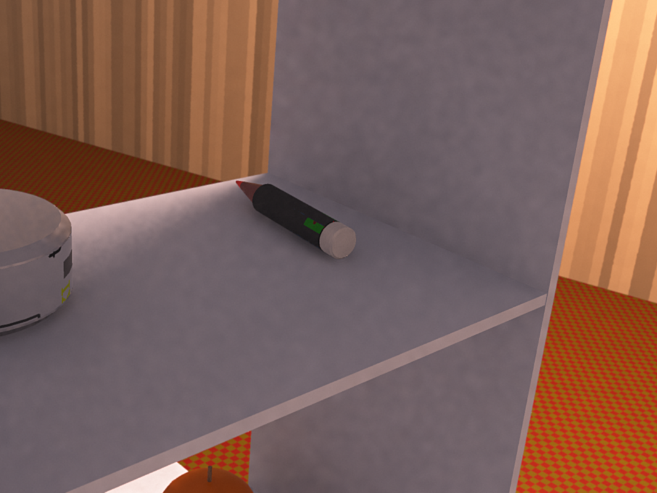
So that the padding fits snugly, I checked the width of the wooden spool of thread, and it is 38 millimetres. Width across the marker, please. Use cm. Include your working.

Distance from the camera ≈ 47.0 cm
Opposite edges: (286, 228), (302, 201)
Apparent span = √((302 − 286)² + (228 − 201)²) = 31 px
Focal length ≈ 930 px
Physical span = distance from the camera × apparent span / focal length = 47.0 × 31 / 930 = 1.6 cm
